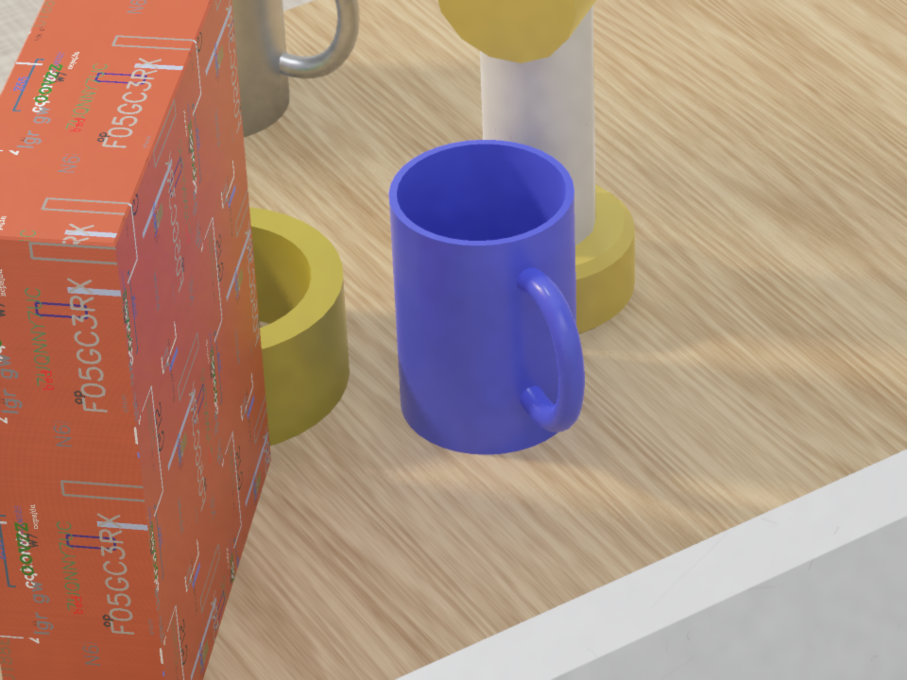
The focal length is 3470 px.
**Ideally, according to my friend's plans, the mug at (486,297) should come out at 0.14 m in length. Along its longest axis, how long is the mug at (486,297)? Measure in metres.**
Around 0.12 m

